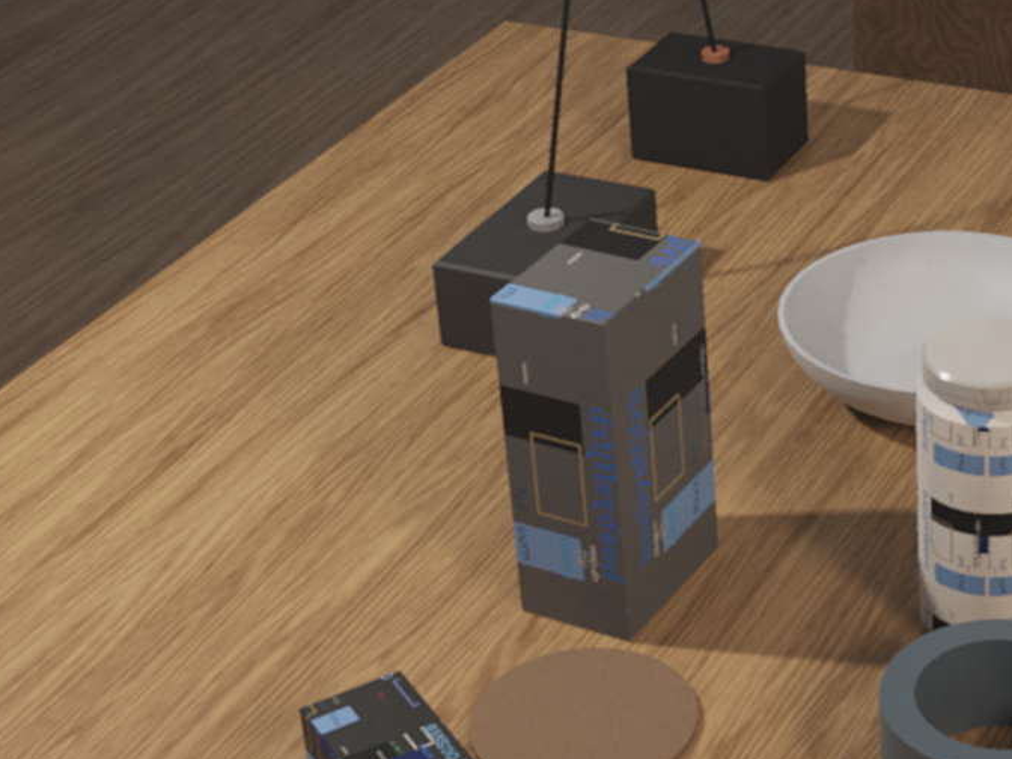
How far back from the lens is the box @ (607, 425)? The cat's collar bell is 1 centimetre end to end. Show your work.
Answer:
Physical size ≈ 20.0 cm
Edges: (592, 219), (617, 638)
Size in the image = √((617 − 592)² + (638 − 219)²) = 420 px
Focal length ≈ 2530 px
Depth = focal length × physical size / size in the image = 2530 × 20.0 / 420 = 120.5 cm
